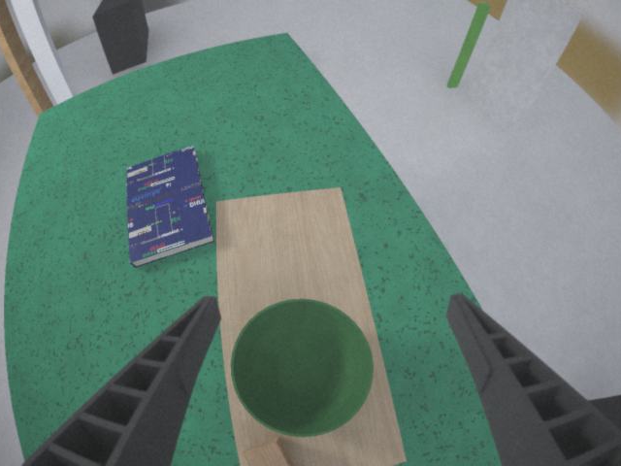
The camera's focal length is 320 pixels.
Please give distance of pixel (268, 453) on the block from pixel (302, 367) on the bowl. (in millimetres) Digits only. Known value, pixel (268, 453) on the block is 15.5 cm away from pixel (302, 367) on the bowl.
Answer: 155
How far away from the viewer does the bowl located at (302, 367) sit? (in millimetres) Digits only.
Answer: 484
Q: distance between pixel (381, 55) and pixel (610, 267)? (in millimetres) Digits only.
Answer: 3329
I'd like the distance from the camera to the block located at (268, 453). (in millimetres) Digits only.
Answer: 372
